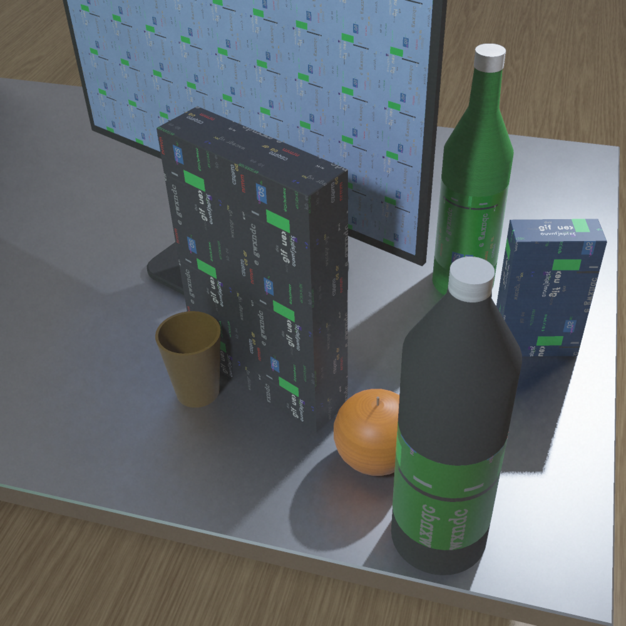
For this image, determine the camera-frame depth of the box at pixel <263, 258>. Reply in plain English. 0.768 m or so.
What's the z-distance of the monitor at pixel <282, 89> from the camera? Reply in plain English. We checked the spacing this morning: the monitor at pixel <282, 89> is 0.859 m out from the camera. 0.859 m, as you mentioned.
